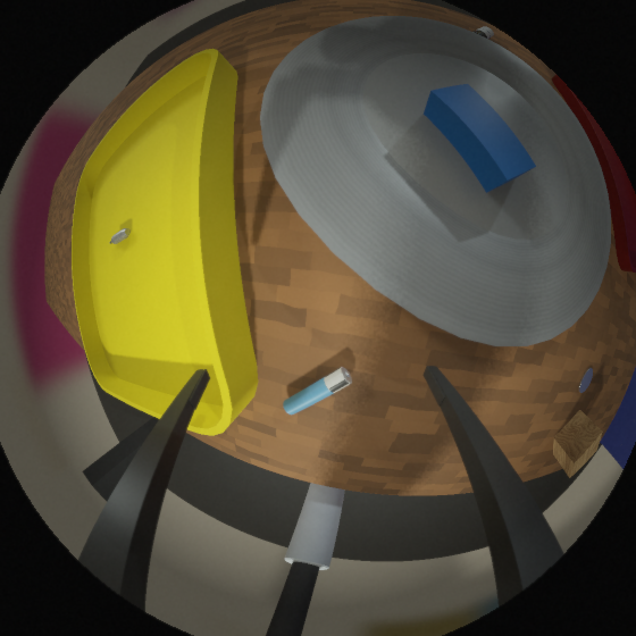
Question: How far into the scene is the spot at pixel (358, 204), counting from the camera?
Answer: 83 mm

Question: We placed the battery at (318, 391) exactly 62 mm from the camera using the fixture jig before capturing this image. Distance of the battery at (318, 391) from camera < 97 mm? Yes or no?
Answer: yes

